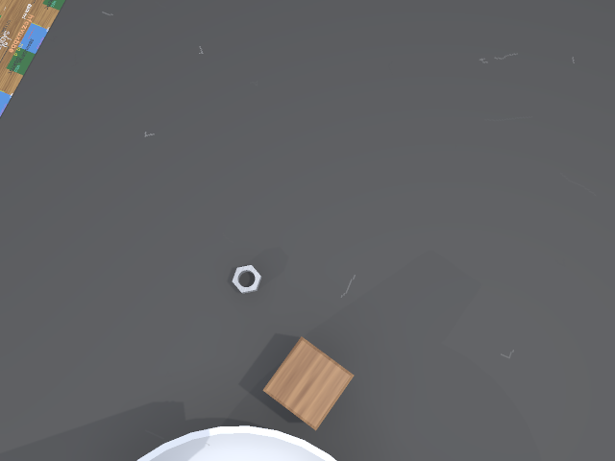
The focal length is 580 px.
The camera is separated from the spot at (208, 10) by 33.1 centimetres.
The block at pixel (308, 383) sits 26.3 centimetres from the camera.
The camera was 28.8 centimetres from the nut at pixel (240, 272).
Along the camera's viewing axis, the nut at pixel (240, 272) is 28.8 centimetres out.
